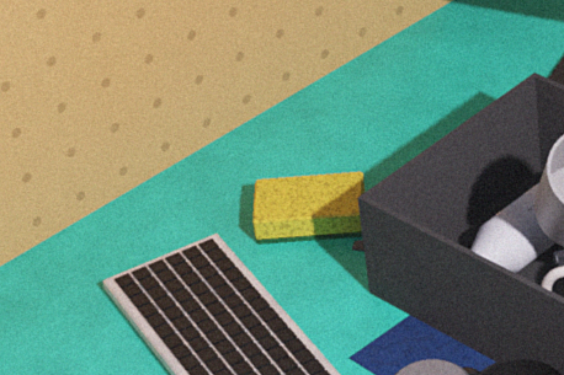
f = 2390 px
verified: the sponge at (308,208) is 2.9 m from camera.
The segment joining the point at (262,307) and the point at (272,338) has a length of 0.06 m.
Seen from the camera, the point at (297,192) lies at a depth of 2.93 m.
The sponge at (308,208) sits 2.9 m from the camera.
